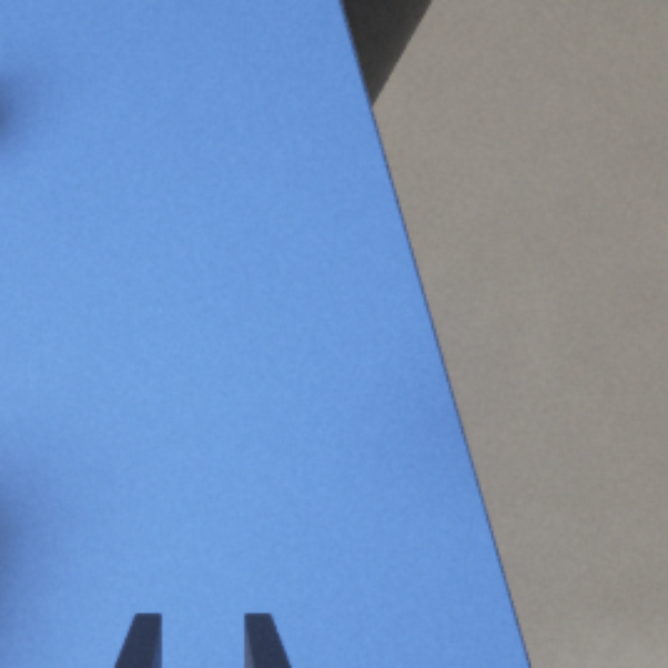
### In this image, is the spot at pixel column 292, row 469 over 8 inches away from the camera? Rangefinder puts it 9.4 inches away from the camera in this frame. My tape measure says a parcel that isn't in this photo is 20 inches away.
Yes.

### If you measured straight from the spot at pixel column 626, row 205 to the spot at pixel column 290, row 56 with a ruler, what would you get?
52.3 inches.

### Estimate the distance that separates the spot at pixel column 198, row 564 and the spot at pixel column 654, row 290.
55.6 inches.

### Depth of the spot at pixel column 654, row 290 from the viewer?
55.7 inches.

